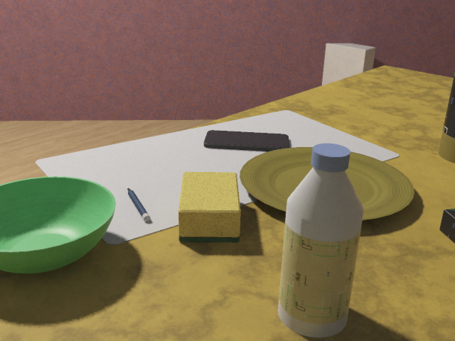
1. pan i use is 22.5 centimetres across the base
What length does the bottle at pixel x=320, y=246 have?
17.1 centimetres.
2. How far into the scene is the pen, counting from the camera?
65 centimetres.
